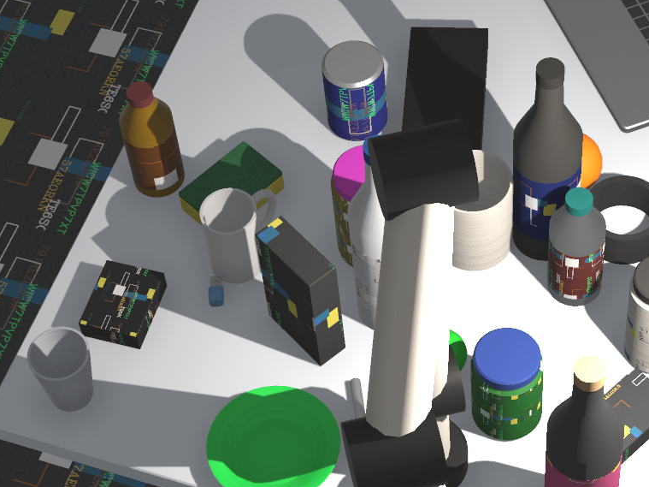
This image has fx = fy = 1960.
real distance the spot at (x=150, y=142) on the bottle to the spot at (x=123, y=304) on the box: 0.19 meters.
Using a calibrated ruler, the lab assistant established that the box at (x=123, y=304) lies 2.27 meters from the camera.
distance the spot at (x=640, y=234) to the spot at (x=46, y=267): 1.38 meters.
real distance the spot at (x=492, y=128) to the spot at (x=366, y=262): 0.35 meters.
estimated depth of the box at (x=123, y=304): 2.27 meters.
